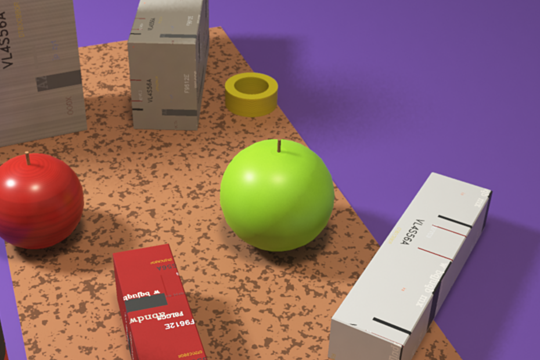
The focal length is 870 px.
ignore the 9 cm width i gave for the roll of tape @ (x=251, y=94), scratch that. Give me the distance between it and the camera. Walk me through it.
Actual size ≈ 4.7 cm
Endpoints: (225, 94), (277, 94)
Size in the image = 277 − 225 = 52 px
Depth = focal length × actual size ÷ size in the image = 870 × 4.7 ÷ 52 = 78.6 cm
